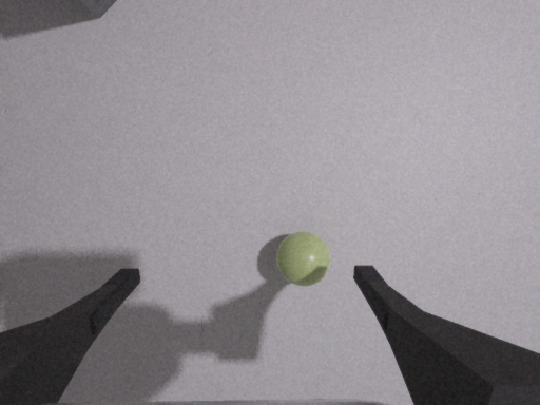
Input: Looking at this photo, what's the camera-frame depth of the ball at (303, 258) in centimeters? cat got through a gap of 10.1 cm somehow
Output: about 13.8 centimeters
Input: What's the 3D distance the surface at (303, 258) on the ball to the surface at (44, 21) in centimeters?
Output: about 21.8 centimeters
